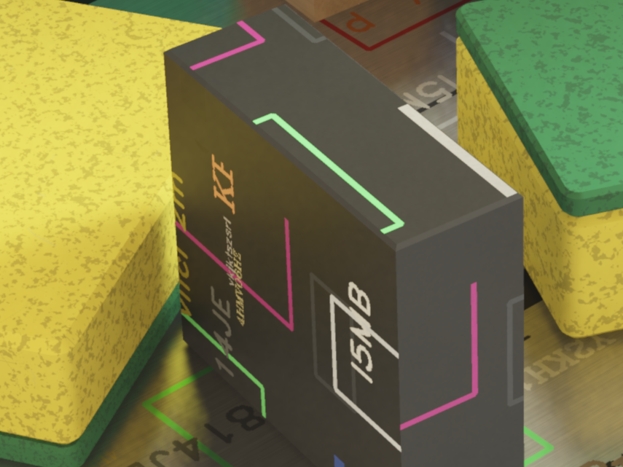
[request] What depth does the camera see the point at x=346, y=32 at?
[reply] 873 millimetres
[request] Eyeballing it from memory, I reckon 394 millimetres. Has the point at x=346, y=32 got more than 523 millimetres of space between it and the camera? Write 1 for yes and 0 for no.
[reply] 1
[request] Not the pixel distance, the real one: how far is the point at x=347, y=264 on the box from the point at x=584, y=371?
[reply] 84 millimetres
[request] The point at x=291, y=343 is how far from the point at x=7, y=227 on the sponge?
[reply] 65 millimetres
